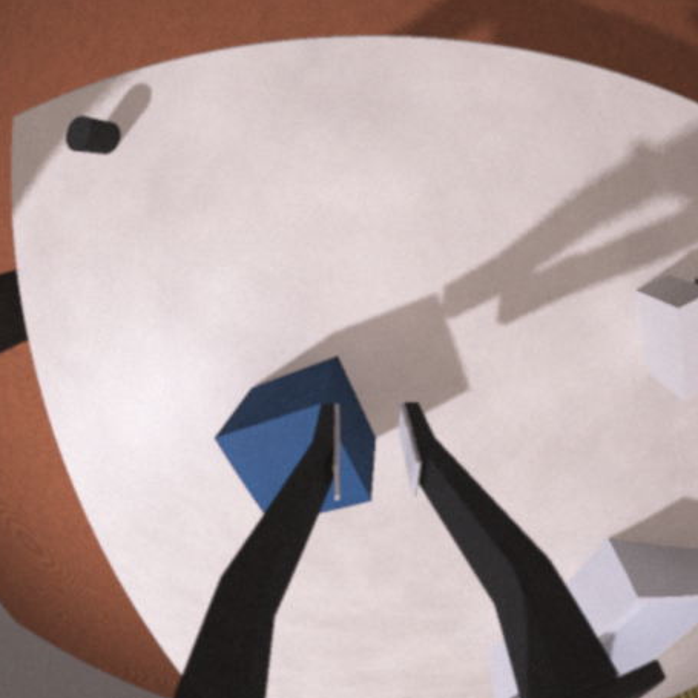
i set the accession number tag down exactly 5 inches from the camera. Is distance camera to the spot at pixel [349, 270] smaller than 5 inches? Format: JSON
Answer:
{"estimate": false}
